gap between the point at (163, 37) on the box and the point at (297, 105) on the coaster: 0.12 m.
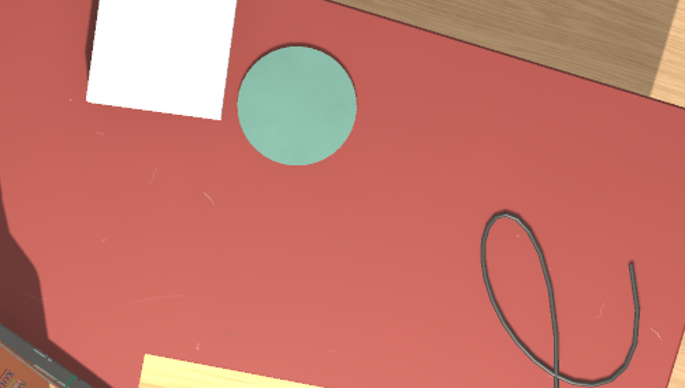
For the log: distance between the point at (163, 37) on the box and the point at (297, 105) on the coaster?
0.12 m

